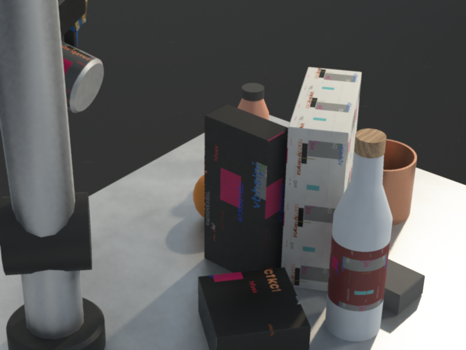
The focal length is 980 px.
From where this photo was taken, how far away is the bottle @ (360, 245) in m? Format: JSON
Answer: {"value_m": 0.985}
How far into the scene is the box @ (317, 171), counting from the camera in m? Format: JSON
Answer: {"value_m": 1.047}
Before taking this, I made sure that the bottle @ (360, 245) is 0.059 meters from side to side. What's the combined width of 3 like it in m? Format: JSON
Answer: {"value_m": 0.177}
